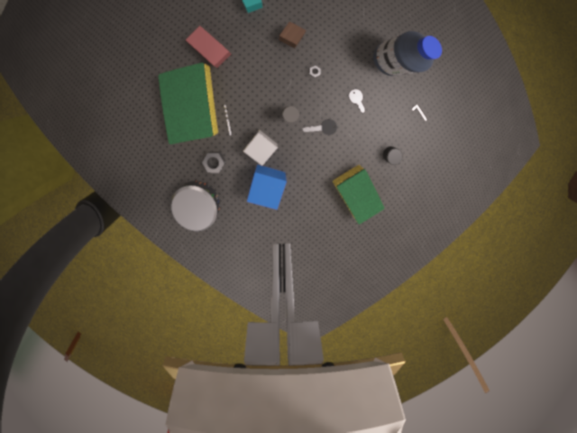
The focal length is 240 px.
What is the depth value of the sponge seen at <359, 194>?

About 38.7 centimetres.

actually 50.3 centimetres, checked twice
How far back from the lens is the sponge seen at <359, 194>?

50.3 centimetres.

